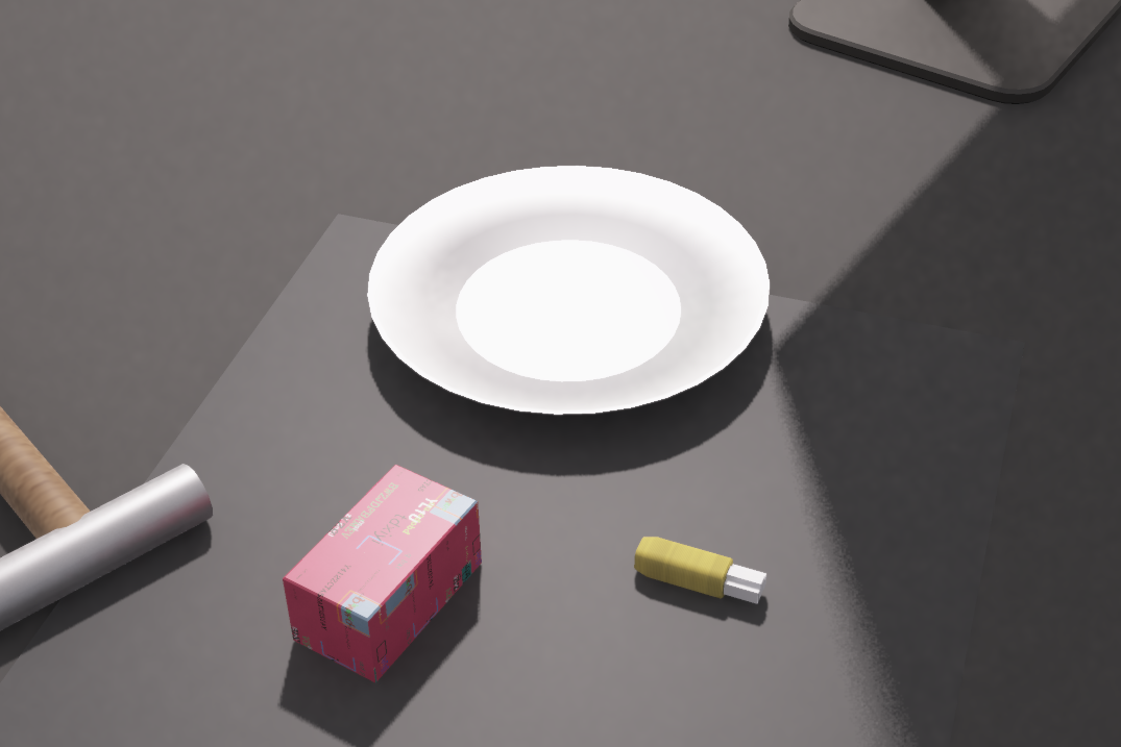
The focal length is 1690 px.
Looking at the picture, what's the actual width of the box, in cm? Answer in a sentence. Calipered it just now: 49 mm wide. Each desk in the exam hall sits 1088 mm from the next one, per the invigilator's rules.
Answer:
For the box, the width is 4.9 cm.
